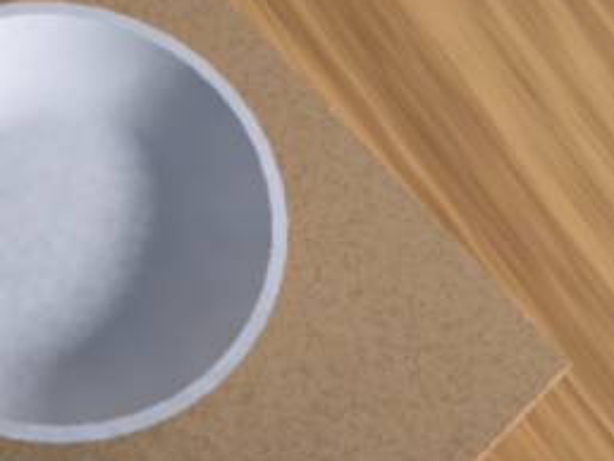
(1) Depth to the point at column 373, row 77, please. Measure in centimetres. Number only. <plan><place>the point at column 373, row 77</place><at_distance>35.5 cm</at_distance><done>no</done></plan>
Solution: 29
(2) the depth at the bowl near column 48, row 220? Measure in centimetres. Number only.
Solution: 21.4
